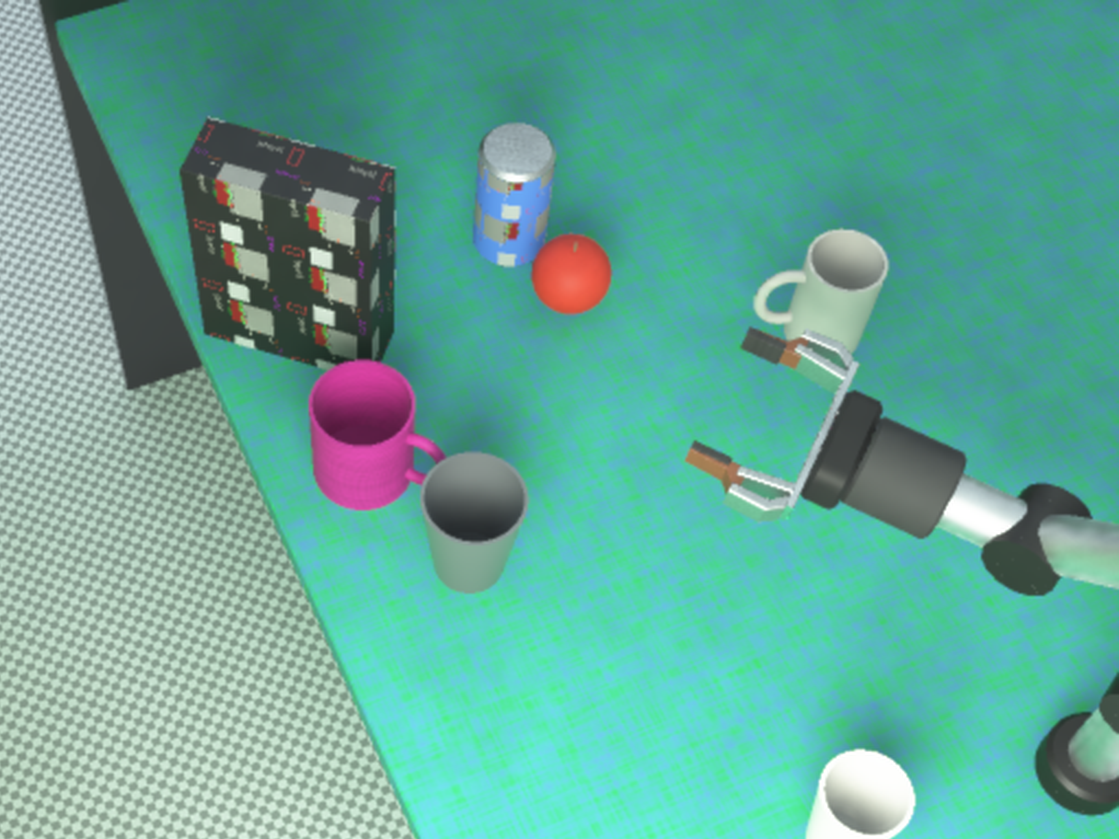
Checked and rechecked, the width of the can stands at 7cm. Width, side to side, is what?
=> 7cm
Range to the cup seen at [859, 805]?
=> 145cm
